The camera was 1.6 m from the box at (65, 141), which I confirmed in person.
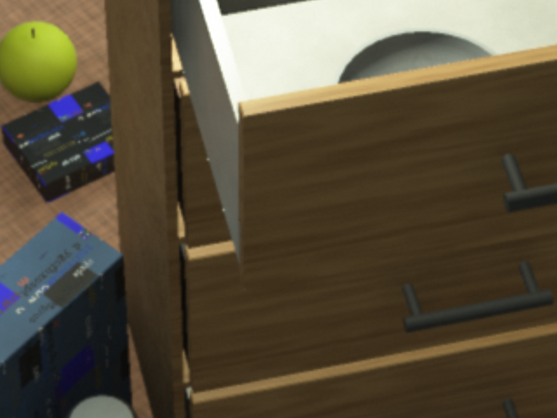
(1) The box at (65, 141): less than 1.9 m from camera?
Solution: yes
